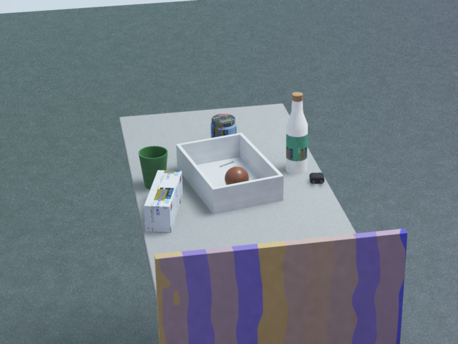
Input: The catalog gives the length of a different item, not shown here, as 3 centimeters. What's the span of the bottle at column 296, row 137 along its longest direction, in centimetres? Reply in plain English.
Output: I'd say 24 centimeters.
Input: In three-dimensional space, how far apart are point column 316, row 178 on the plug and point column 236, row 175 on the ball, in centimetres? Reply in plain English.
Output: It's about 23 centimeters.
